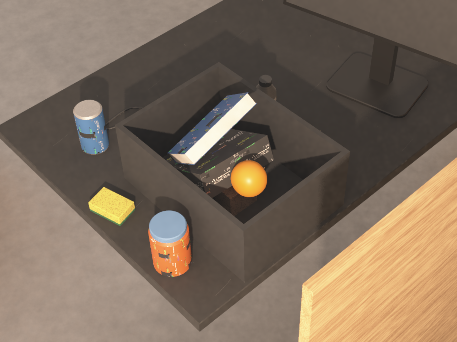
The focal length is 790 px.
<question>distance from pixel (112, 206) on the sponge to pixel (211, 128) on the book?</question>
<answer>About 1ft.</answer>
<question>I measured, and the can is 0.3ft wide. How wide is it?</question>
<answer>0.3ft.</answer>
